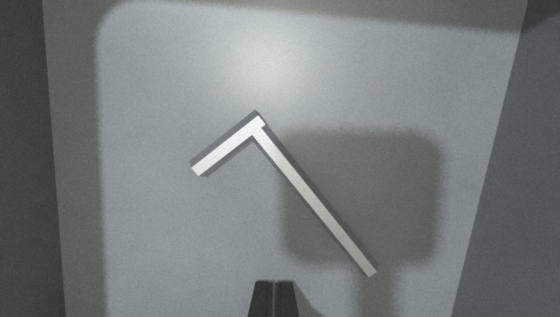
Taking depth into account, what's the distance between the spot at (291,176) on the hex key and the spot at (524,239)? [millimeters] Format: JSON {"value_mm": 64}
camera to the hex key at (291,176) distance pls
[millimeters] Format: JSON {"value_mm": 115}
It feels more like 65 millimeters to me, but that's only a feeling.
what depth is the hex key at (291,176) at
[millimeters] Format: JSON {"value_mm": 115}
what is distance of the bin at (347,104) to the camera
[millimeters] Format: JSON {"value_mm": 115}
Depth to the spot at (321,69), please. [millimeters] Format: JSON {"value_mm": 112}
